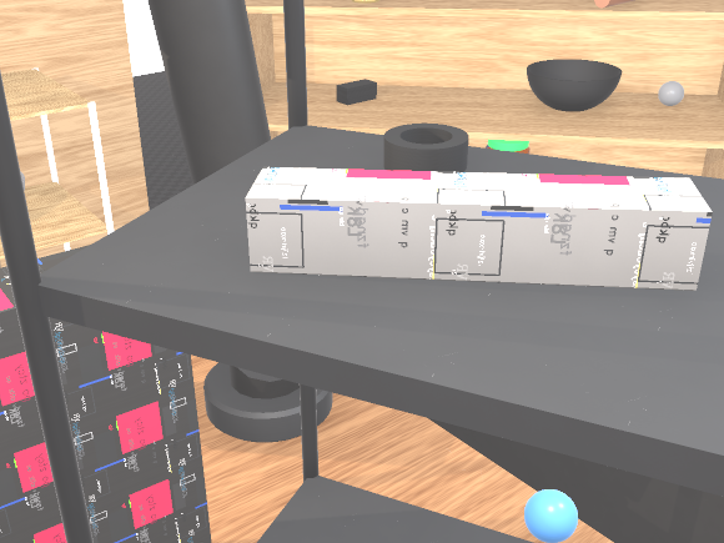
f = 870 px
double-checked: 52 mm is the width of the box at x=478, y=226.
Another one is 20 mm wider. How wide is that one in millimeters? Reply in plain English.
Going by the figure you gave, it's 72 mm.
